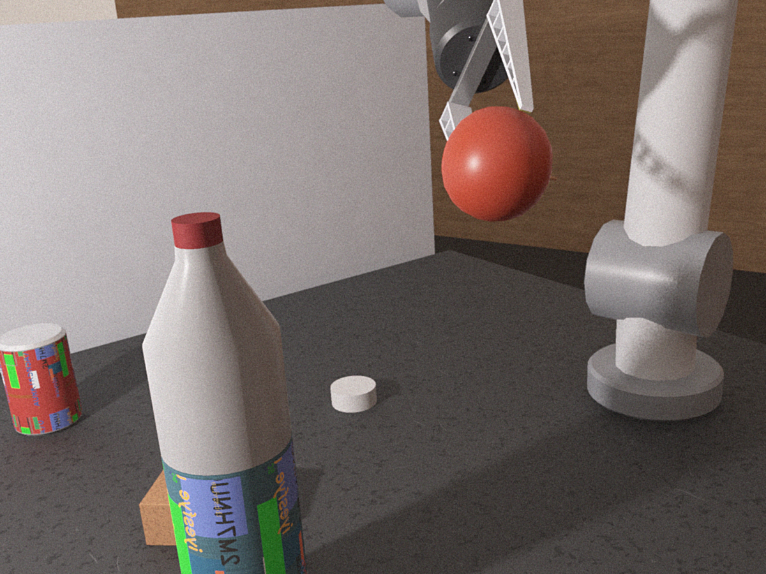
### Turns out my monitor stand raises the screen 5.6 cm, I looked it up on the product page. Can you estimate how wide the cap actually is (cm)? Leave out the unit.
5.1

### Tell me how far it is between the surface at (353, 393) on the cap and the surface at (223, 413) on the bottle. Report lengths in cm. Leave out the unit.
41.6

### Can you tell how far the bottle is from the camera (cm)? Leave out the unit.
49

